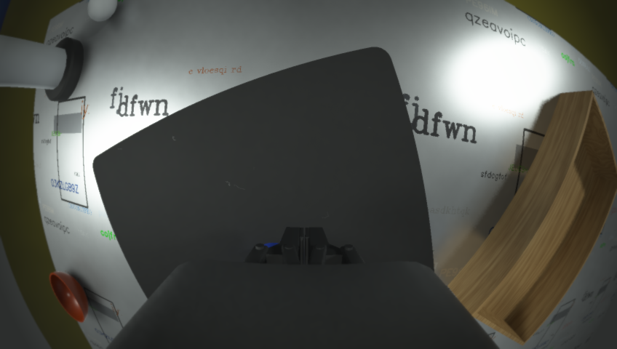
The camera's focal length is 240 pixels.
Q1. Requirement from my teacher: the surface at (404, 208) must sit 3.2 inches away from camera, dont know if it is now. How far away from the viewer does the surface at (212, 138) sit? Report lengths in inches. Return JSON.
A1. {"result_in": 8}

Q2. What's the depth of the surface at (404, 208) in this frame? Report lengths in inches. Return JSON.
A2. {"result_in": 8.2}

